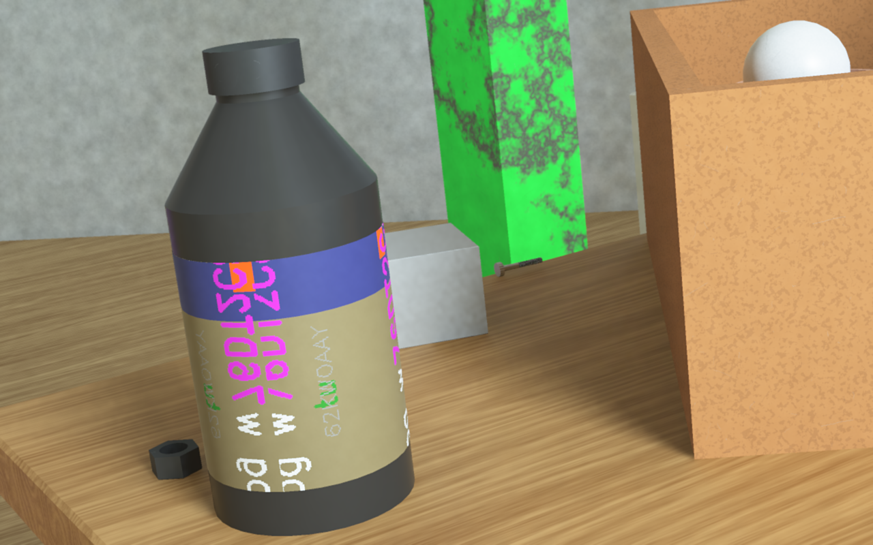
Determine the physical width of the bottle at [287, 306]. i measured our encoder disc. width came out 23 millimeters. That'd be about 65 millimeters.
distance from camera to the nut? Roughly 494 millimeters from the viewpoint.
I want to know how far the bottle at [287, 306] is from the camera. Around 421 millimeters.
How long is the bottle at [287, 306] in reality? It measures roughly 152 millimeters.
